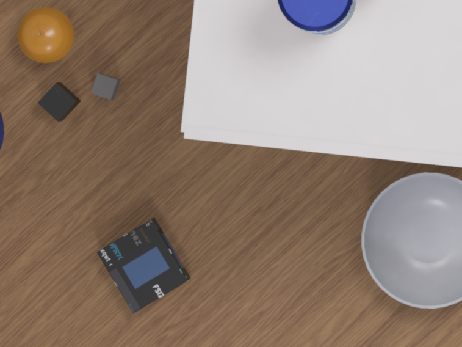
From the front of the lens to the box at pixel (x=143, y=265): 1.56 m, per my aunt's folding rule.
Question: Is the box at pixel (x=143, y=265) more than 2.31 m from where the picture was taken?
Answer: No.

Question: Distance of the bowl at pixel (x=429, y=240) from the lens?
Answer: 1.58 m.

